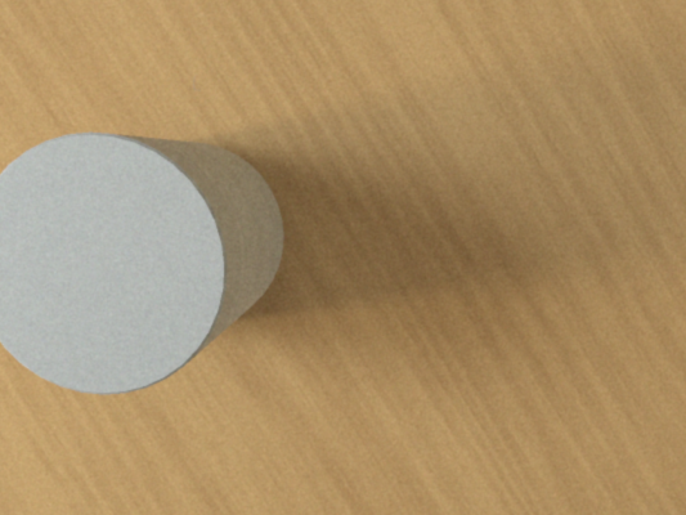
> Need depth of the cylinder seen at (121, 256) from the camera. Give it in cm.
12.4 cm
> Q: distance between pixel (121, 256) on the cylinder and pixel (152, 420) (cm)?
7.4 cm
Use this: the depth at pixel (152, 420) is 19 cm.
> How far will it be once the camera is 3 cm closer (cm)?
16 cm
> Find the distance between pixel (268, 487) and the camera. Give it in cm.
18.9 cm
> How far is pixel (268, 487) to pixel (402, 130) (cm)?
9.2 cm
